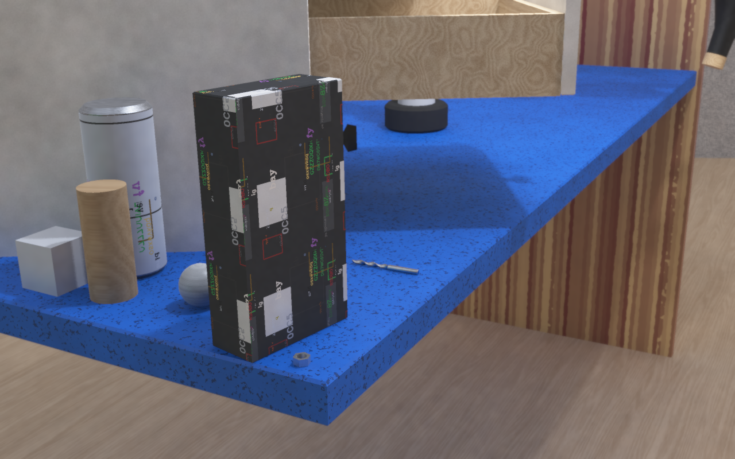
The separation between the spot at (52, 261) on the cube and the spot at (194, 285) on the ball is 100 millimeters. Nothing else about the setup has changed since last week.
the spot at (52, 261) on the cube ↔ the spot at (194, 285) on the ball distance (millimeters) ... 100
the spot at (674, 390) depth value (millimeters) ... 1478
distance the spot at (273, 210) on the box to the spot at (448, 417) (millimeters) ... 1025
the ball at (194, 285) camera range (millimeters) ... 519
